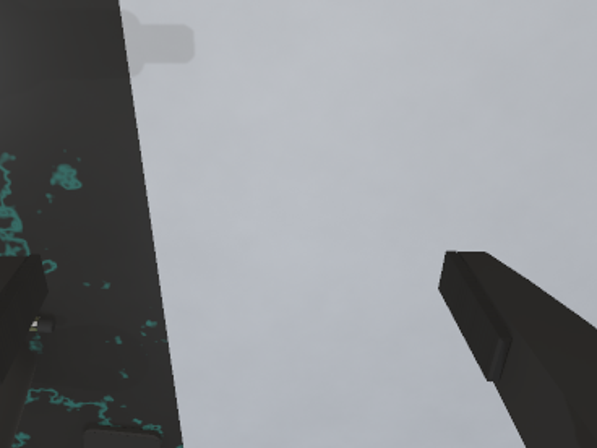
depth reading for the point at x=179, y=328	43.7 cm.
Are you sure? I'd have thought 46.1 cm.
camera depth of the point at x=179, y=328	43.7 cm.
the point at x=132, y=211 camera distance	37.5 cm.
